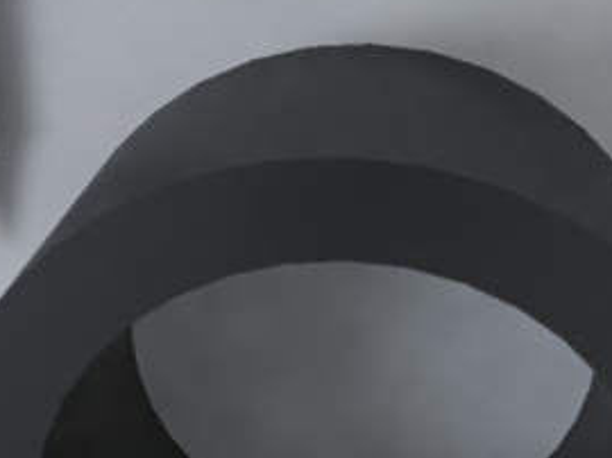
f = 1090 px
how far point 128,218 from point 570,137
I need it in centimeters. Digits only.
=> 6.3
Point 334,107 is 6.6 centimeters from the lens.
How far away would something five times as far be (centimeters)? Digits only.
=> 33
